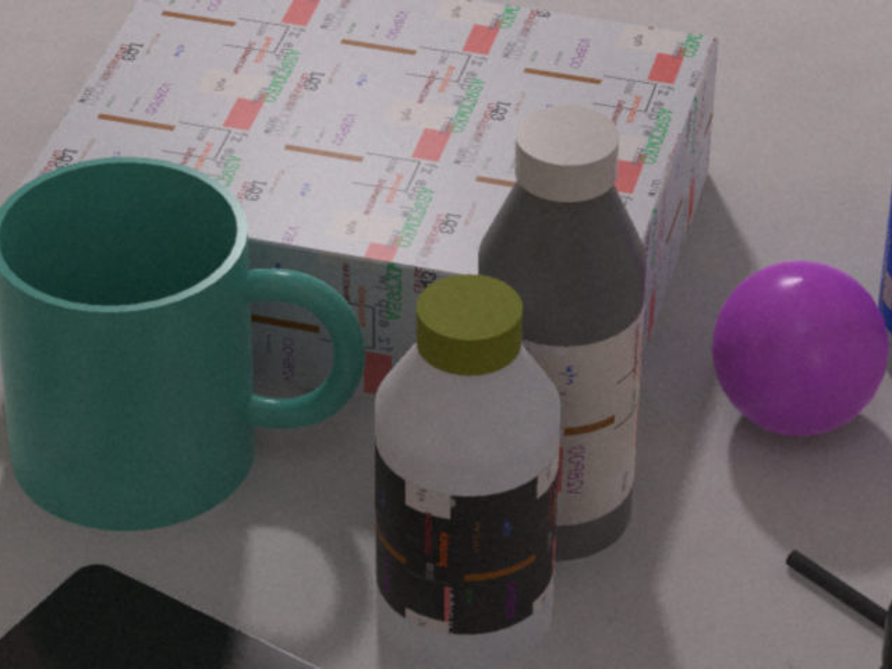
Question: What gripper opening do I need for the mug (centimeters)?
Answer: 11.1 cm

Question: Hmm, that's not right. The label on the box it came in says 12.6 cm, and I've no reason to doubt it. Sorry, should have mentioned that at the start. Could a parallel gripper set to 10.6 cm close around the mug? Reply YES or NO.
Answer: NO

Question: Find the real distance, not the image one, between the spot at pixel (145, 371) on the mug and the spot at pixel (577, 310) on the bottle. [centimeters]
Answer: 15.3 cm

